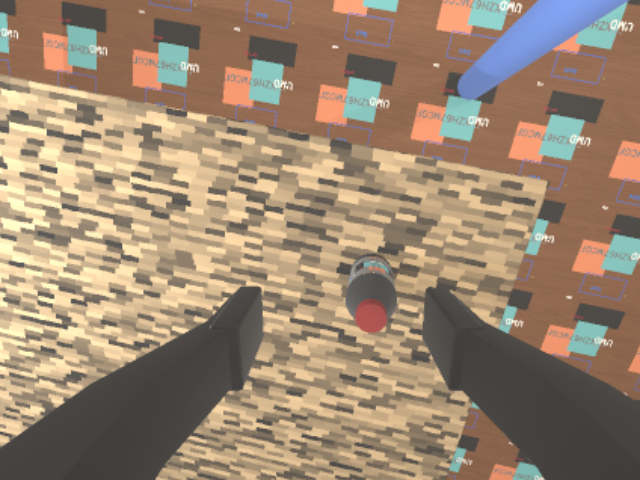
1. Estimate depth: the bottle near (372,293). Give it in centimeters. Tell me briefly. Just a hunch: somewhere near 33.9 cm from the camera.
Around 33.8 cm.
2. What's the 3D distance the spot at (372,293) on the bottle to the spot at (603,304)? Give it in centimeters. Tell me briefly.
About 136.3 cm, straight-line.
